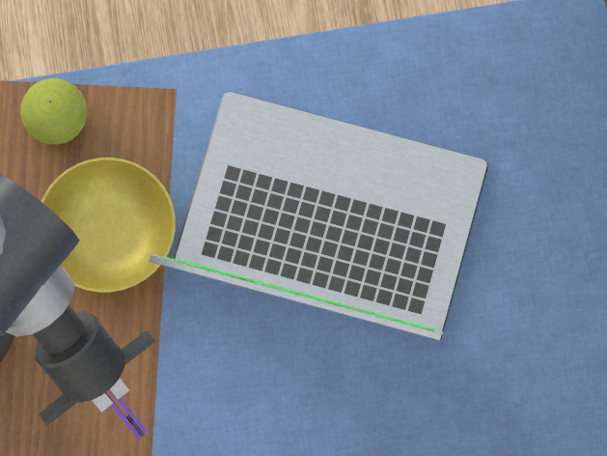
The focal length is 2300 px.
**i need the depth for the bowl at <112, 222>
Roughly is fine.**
roughly 2.7 m

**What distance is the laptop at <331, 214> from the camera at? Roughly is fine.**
roughly 2.7 m

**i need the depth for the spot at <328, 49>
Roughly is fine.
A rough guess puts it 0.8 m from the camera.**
roughly 2.7 m

